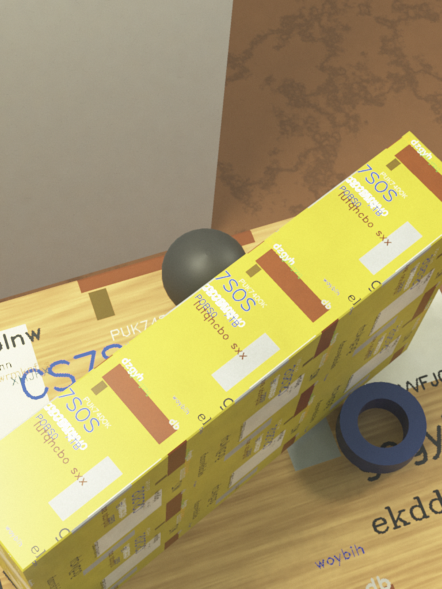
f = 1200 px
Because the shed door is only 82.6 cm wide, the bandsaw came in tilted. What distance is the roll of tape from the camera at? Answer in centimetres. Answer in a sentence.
Its depth is about 75 cm.

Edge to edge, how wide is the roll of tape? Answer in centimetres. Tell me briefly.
5.3 cm

